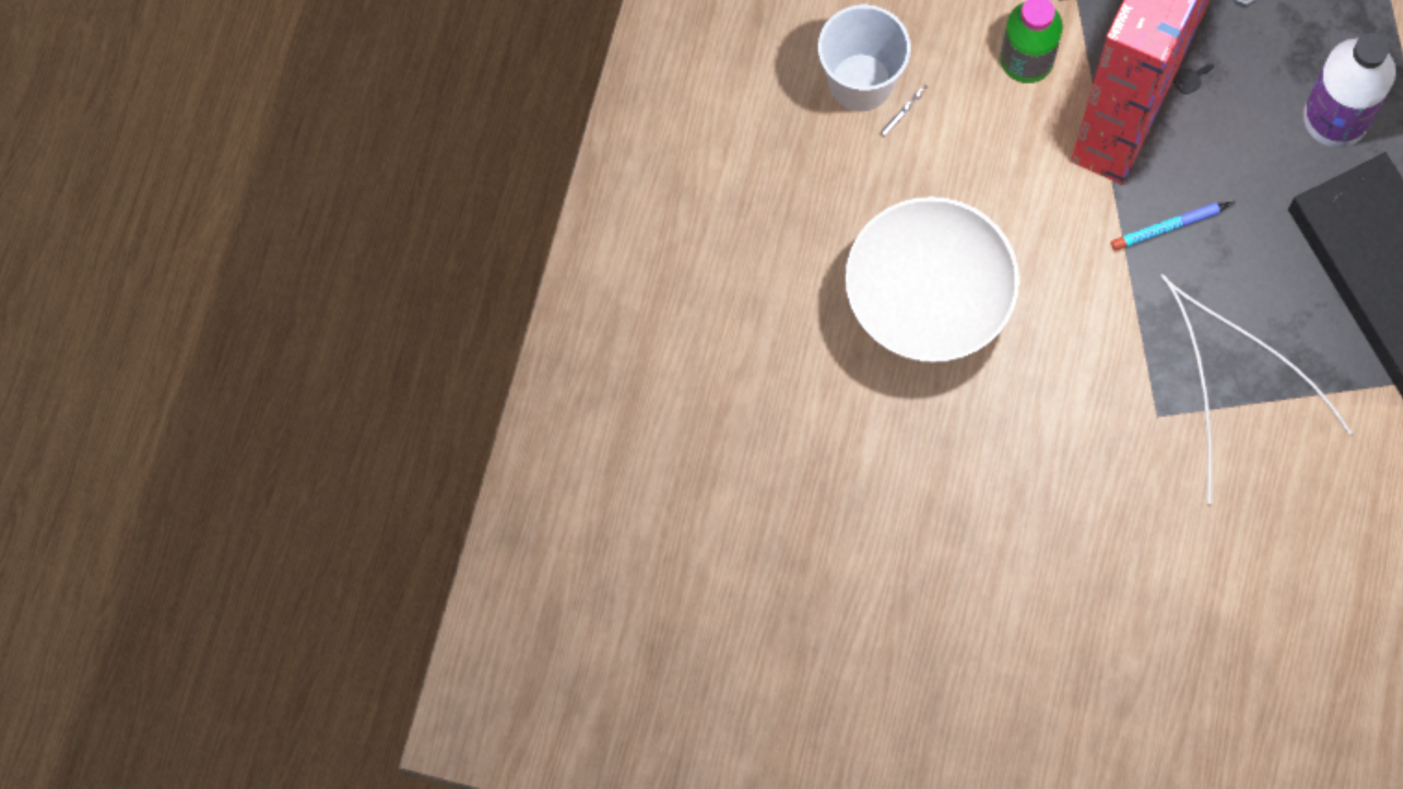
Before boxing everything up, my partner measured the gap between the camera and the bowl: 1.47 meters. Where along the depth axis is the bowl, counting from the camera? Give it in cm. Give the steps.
Distance from the camera = 147.0 cm (given)
Answer: 147.0 cm
